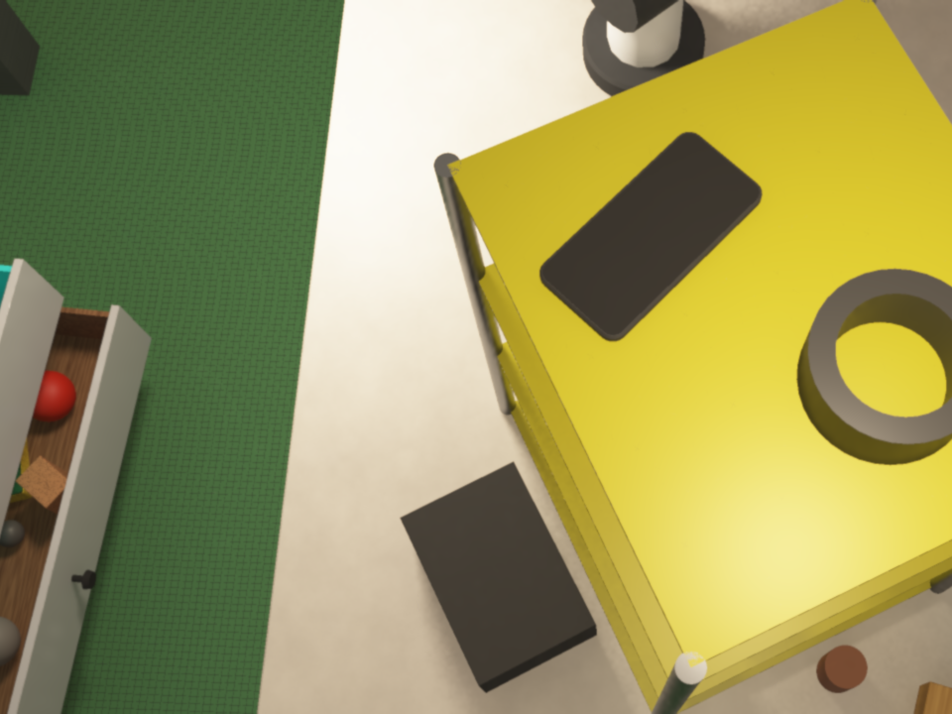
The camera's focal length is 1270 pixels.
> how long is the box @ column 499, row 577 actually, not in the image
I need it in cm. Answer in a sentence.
It's 18.4cm long.
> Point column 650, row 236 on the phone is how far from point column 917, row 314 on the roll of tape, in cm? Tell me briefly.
approx 17.3cm
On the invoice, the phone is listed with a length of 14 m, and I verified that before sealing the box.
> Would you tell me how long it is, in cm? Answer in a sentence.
It looks closer to 14.4cm, so I'd double-check that 14 m.
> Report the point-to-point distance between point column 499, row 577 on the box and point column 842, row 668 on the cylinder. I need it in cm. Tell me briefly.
Roughly 33.4cm.
